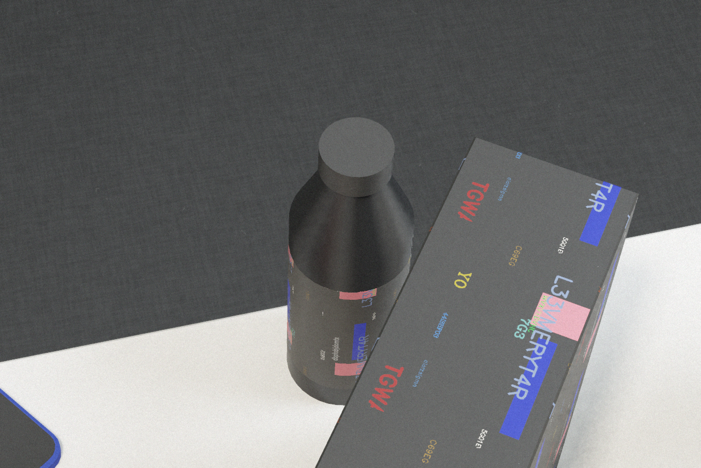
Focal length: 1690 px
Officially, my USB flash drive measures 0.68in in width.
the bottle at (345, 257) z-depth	27in
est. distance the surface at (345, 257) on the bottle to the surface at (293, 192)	38in
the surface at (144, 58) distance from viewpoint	69in
